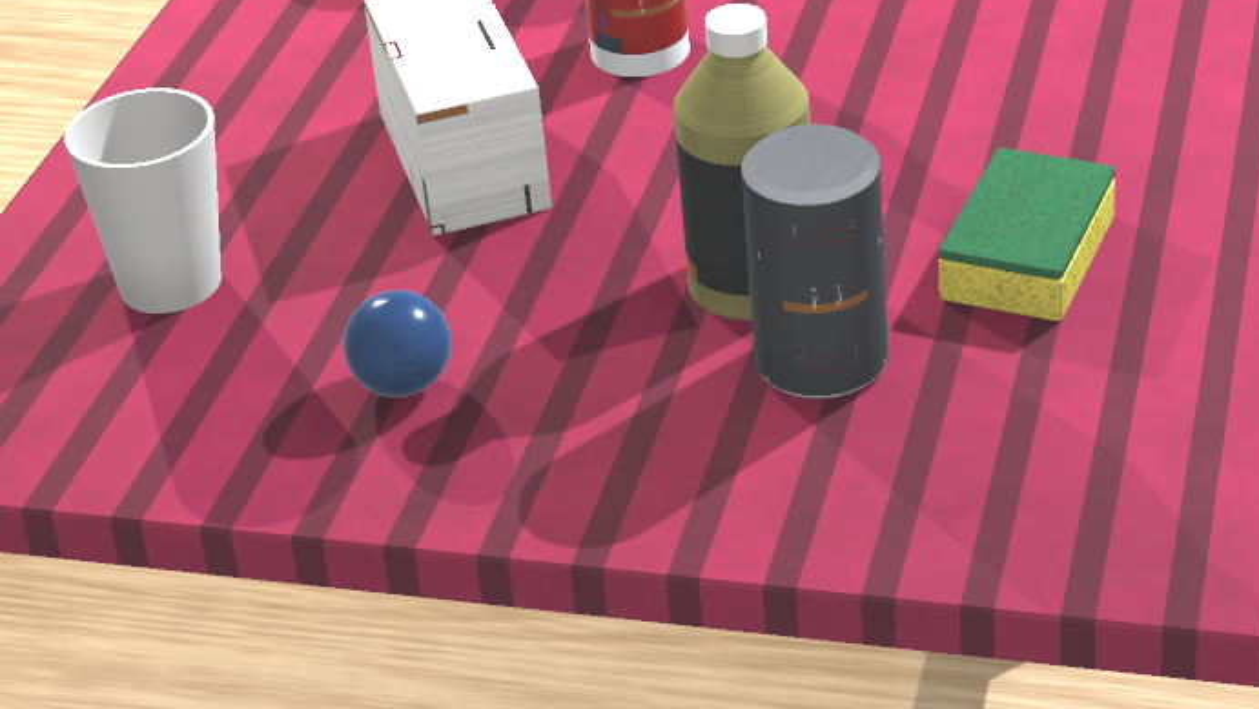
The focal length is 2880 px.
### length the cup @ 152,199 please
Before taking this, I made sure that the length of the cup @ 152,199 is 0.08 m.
0.08 m

